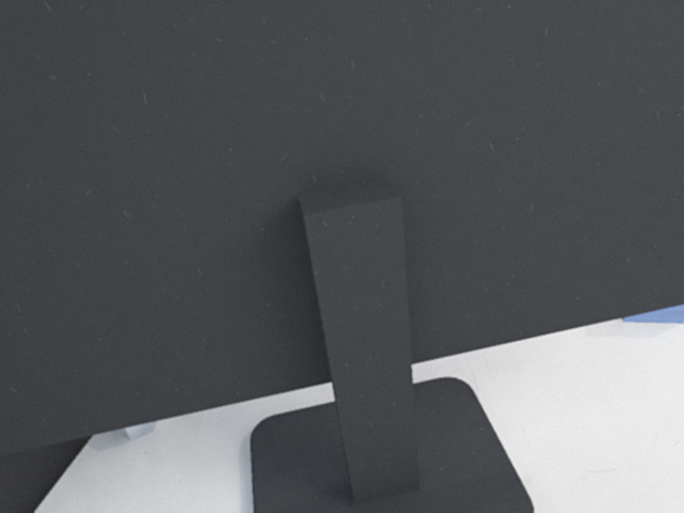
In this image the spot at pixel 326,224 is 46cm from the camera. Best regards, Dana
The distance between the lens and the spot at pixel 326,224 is 46cm.
